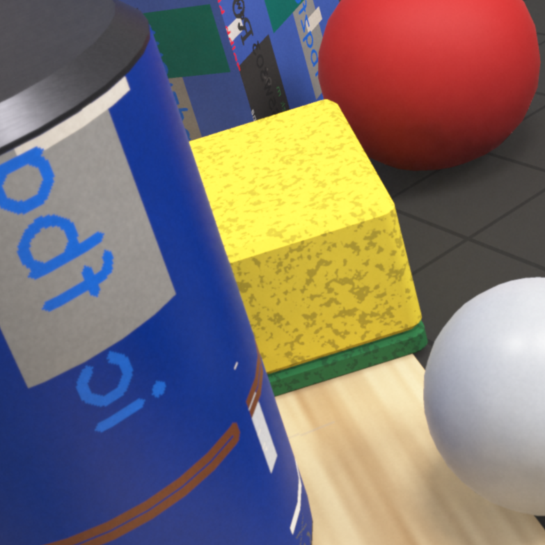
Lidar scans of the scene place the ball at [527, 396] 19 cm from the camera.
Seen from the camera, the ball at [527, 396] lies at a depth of 19 cm.
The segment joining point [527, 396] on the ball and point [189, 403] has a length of 6 cm.
